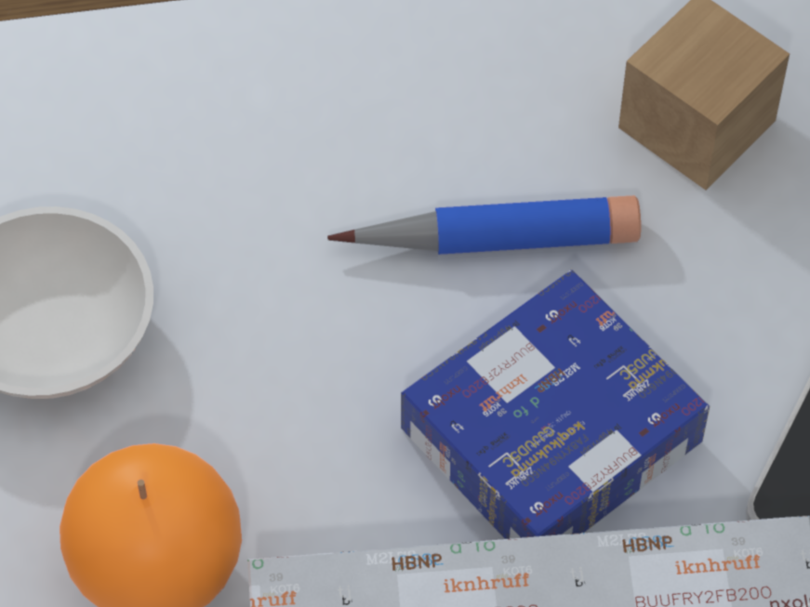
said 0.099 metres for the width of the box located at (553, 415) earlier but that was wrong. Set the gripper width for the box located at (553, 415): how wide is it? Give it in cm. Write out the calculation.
Distance from the camera ≈ 94.6 cm
Edge pixels: (458, 488), (646, 344)
Size in pixels = √((646 − 458)² + (488 − 344)²) = 237 px
Focal length ≈ 2600 px
Physical size = distance from the camera × size in pixels / focal length = 94.6 × 237 / 2600 = 8.6 cm
